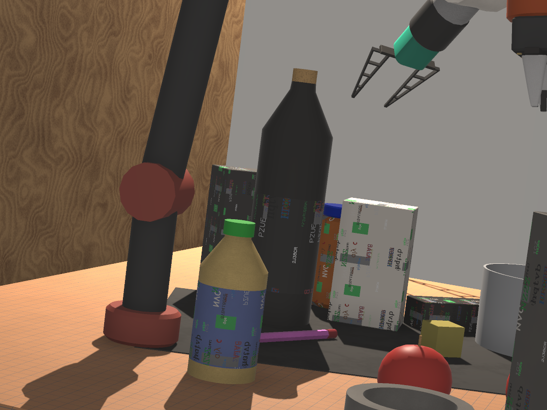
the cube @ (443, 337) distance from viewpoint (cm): 135.2
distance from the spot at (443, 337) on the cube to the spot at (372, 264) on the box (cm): 16.5
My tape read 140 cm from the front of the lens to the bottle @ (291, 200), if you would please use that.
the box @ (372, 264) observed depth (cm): 147.1
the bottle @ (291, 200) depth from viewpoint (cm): 140
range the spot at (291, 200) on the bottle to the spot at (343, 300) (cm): 16.4
